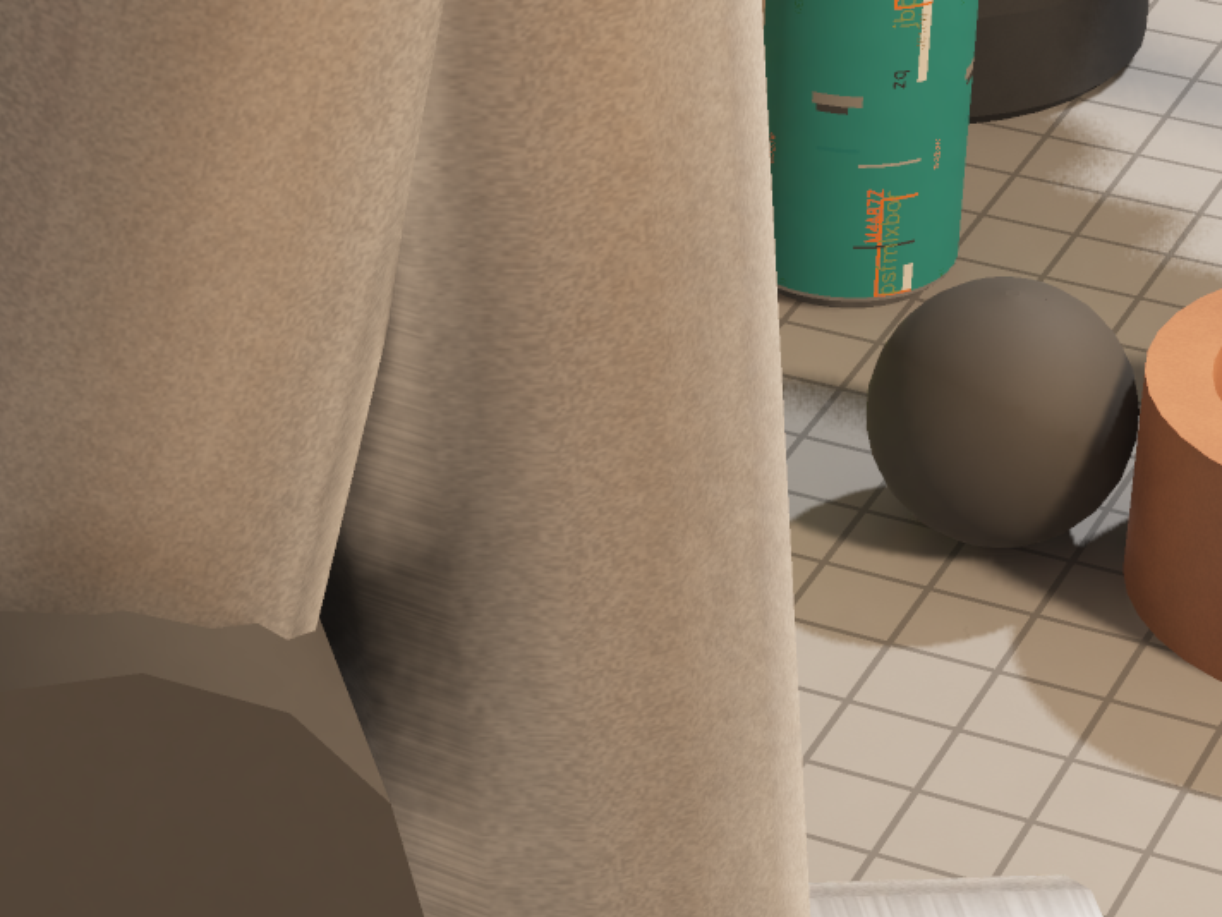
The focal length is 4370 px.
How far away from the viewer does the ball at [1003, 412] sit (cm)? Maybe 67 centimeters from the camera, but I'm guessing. 89.1
